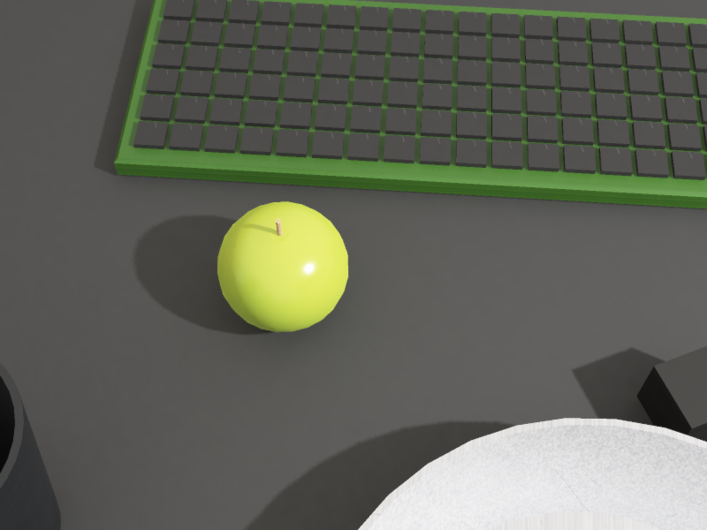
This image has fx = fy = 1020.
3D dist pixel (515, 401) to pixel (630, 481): 6.7 centimetres
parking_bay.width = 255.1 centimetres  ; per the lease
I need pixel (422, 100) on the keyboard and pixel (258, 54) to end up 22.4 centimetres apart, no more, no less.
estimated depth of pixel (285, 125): 54.7 centimetres
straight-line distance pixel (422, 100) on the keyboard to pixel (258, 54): 9.7 centimetres
